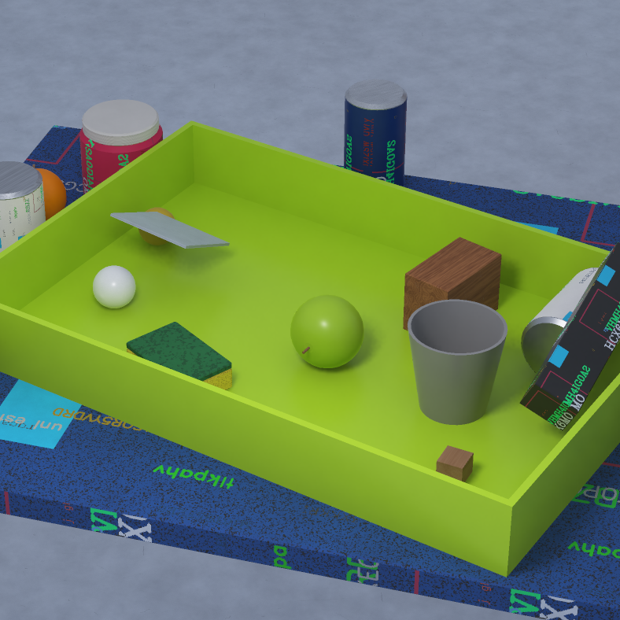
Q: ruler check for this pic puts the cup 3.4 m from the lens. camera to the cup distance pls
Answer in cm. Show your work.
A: Distance = 340.0 cm, as given
There's nothing to calculate: the depth is 340.0 cm.
